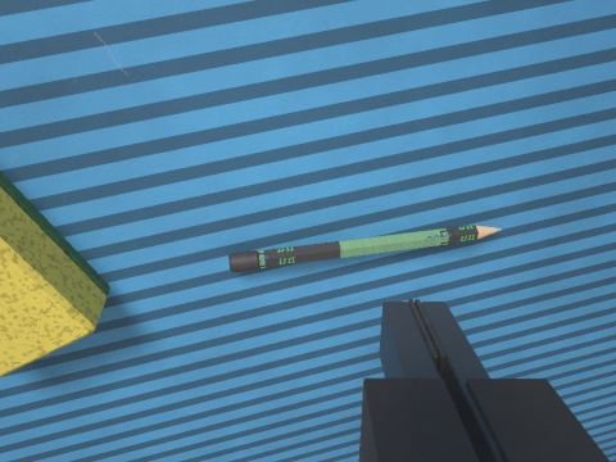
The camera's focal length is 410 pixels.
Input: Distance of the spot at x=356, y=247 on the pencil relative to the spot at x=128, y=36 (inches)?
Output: 4.9 inches
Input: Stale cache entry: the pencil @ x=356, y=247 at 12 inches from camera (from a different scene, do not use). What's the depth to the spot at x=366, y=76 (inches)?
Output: 6.4 inches
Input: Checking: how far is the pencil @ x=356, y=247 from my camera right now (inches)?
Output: 7.6 inches
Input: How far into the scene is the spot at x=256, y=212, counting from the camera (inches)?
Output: 7.2 inches
